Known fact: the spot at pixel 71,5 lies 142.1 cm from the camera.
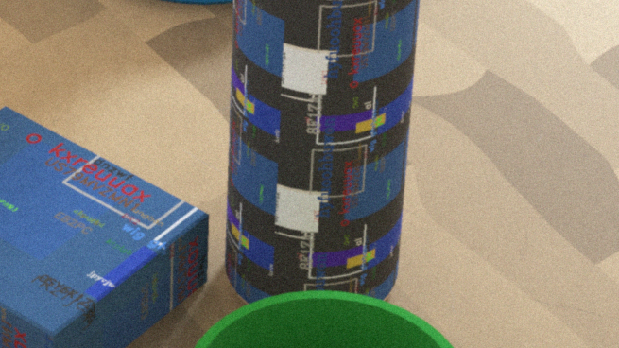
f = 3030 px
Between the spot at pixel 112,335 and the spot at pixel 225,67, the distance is 20.4 cm.
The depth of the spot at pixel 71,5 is 142.1 cm.
